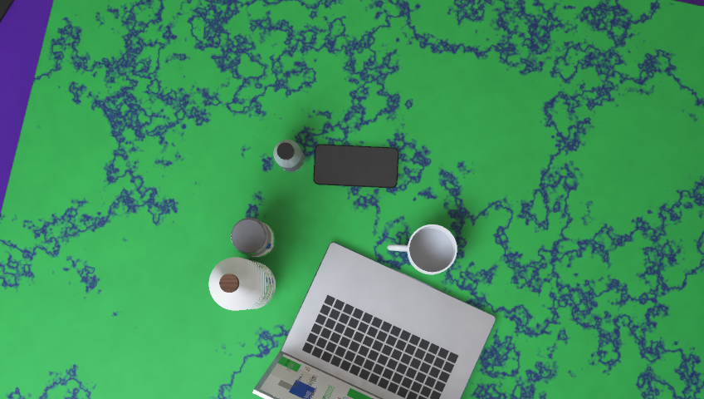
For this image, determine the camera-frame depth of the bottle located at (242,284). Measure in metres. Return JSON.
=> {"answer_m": 1.92}
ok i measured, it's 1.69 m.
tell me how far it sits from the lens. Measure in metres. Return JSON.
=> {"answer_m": 1.69}
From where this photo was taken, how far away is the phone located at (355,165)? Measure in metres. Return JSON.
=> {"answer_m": 1.94}
